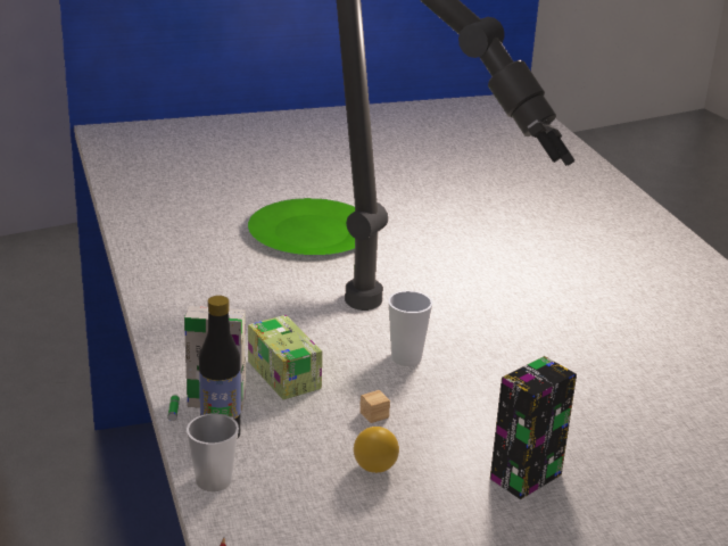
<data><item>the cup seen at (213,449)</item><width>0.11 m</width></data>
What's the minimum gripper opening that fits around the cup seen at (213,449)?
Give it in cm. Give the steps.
Physical span = 11.0 cm (from the question)
Answer: 11.0 cm
